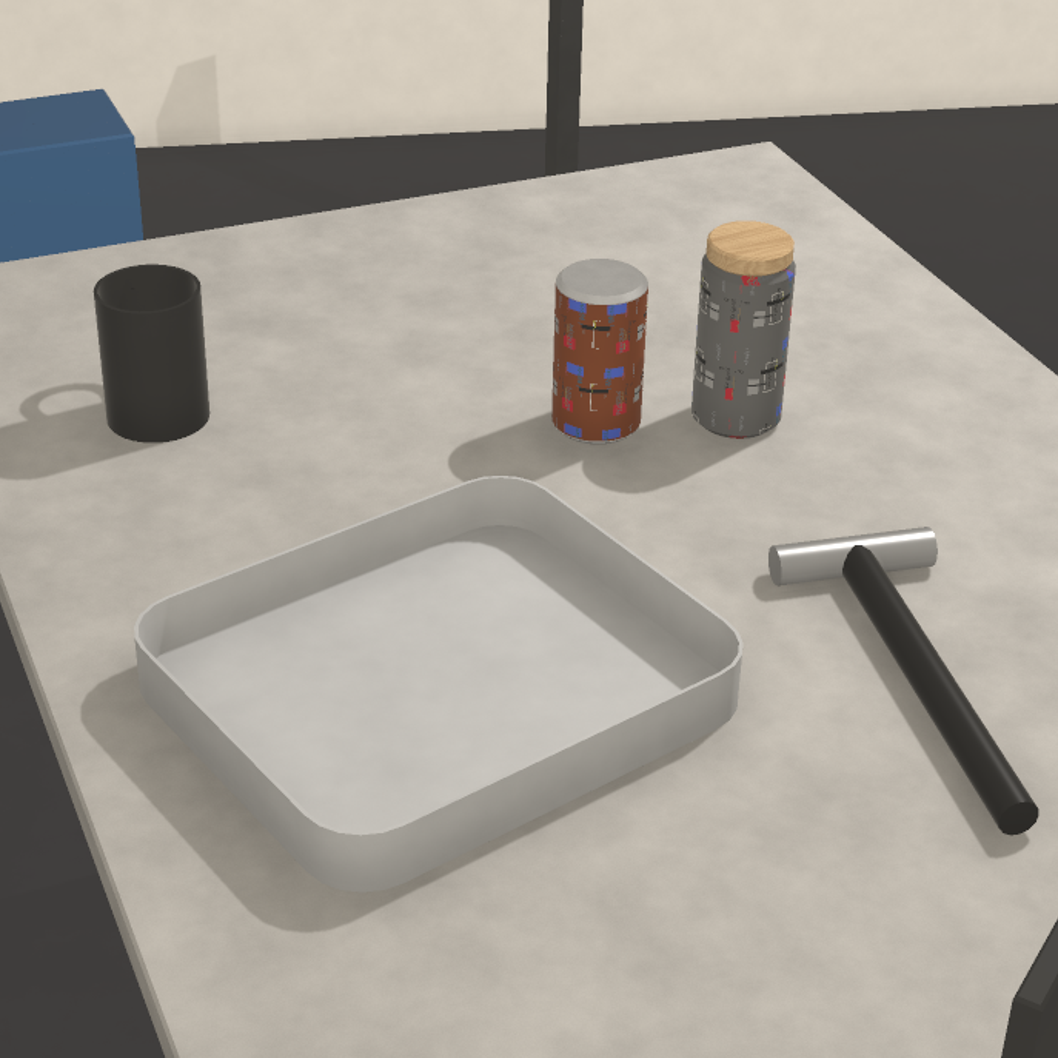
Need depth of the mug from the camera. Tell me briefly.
I'd say 152 cm.
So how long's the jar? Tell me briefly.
16 cm or so.
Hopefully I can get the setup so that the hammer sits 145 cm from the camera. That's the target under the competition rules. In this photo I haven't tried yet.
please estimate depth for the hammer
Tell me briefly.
The camera is 133 cm from the hammer.
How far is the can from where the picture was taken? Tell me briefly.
The camera is 153 cm from the can.
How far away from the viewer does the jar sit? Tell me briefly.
Roughly 153 cm from the viewpoint.
